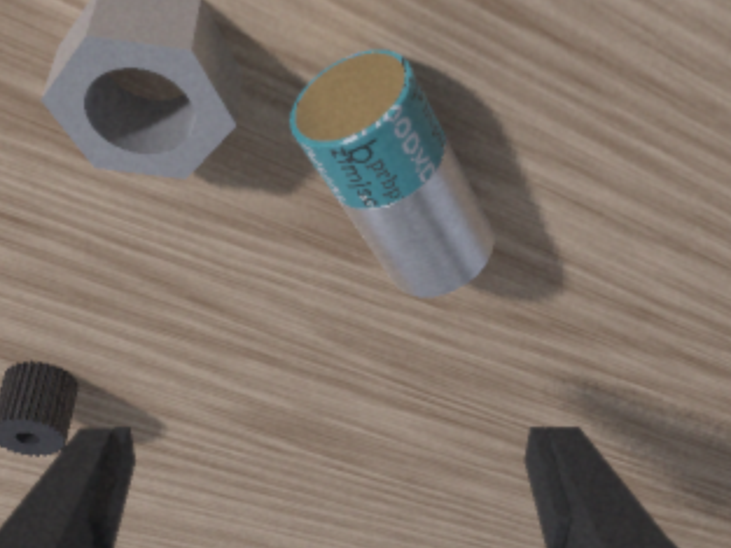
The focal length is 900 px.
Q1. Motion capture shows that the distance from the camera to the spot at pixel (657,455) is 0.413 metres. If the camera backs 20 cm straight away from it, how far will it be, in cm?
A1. 61.3 cm

